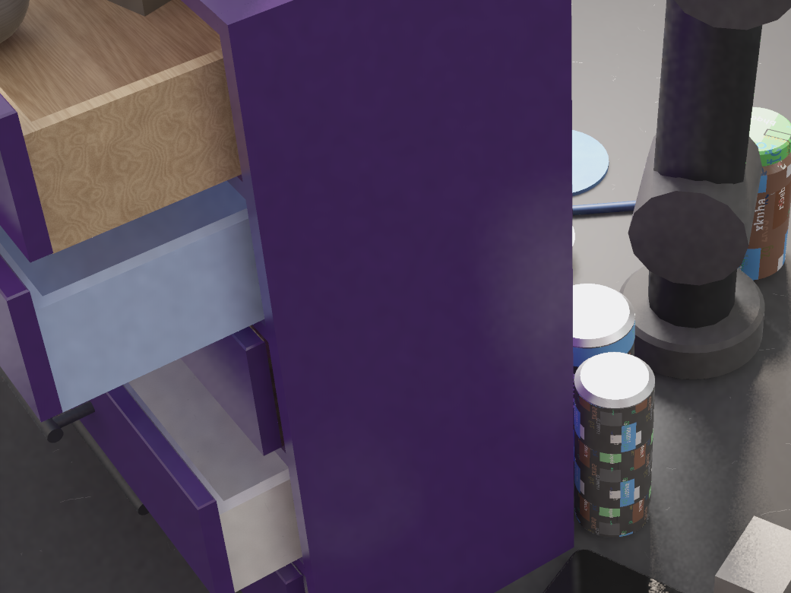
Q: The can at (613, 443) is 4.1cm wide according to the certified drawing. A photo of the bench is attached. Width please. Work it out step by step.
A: True size ≈ 4.1 cm (your figure)
So the width is 4.1 cm.
